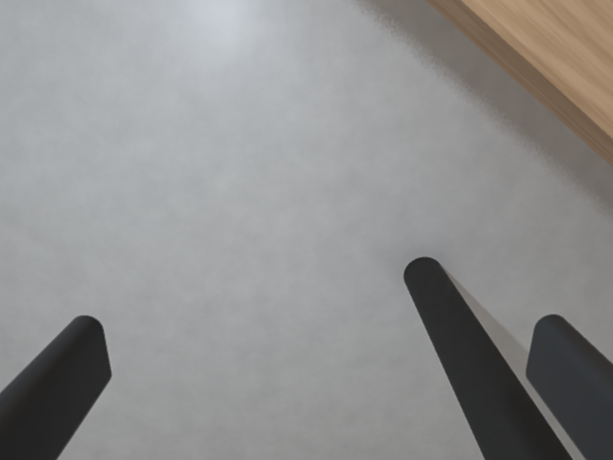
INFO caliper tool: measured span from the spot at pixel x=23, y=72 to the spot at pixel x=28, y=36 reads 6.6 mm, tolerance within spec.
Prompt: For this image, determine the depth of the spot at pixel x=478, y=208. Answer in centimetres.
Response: The spot at pixel x=478, y=208 sits about 91.7 centimetres away.

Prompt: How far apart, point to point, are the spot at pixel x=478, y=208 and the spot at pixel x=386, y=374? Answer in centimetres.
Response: My estimate is 46.6 centimetres.

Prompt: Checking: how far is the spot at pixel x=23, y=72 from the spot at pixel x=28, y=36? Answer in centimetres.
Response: It looks closer to 6.6 centimetres, so I'd double-check that 6.6 mm.

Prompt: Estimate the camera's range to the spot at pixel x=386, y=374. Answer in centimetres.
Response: Maybe 106.7 centimetres.

